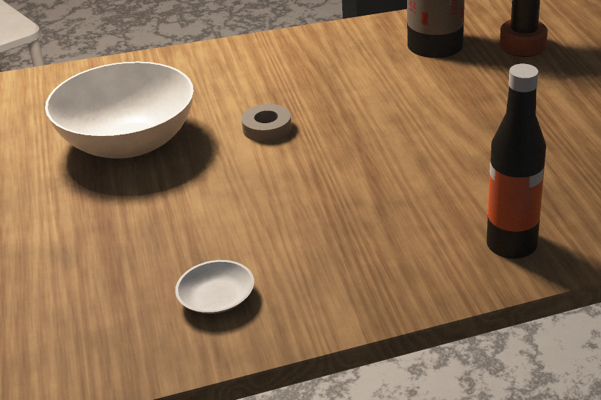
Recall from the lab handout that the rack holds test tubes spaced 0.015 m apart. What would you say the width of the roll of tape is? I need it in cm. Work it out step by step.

Depth ≈ 133.4 cm
Endpoints: (242, 122), (291, 122)
Apparent span = 291 - 242 = 49 px
Focal length ≈ 990 px
Physical span = depth × apparent span / focal length = 133.4 × 49 / 990 = 6.6 cm
